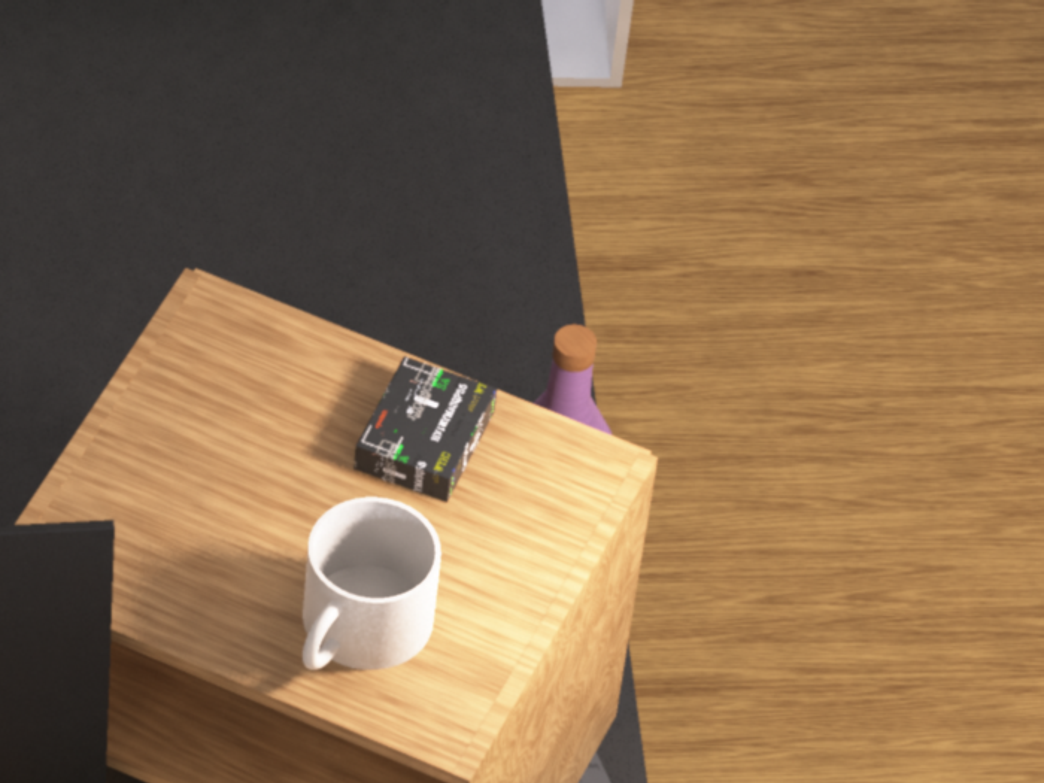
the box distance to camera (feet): 12.4
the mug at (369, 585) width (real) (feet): 0.3
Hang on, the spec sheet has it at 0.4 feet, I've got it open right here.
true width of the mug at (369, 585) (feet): 0.4
